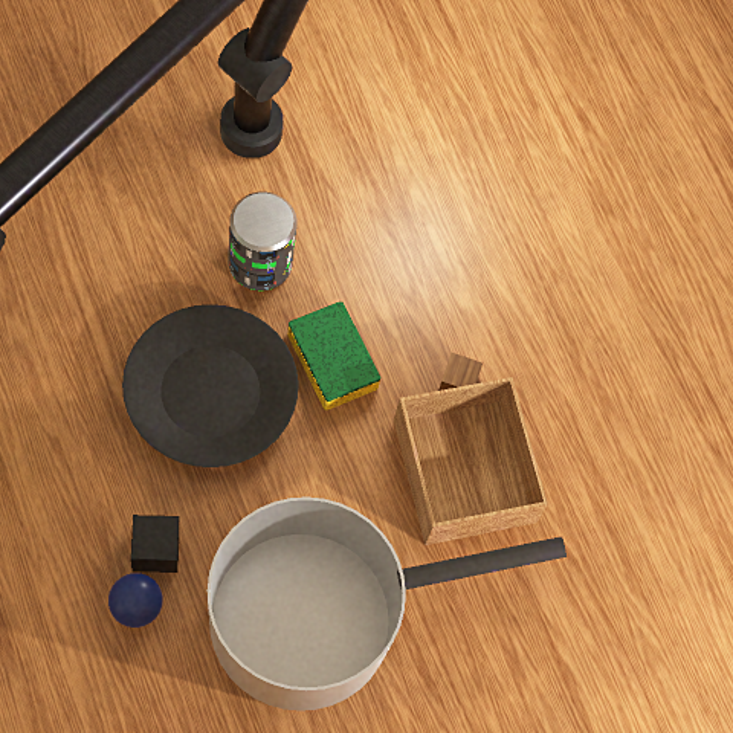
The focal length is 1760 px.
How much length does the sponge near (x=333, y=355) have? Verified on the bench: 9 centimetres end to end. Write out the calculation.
True size ≈ 9.0 cm (your figure)
There's nothing to calculate: the length is 9.0 cm.
